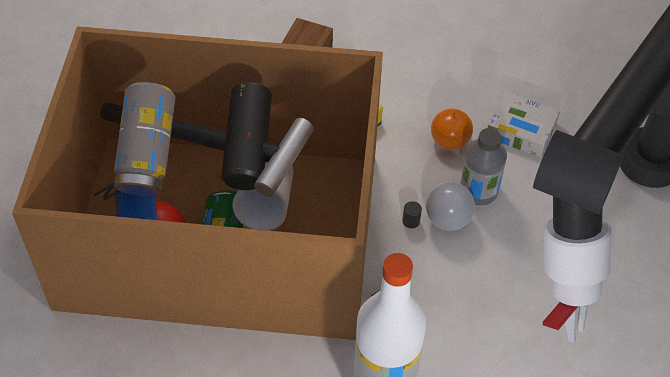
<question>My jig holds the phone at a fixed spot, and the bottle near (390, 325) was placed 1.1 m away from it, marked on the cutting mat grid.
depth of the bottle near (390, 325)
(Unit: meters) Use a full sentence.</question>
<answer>The distance from the camera to the bottle near (390, 325) is 1.1 m.</answer>
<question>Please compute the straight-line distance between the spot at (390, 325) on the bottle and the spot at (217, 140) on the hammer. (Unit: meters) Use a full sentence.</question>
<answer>The spot at (390, 325) on the bottle and the spot at (217, 140) on the hammer are 0.365 m apart.</answer>
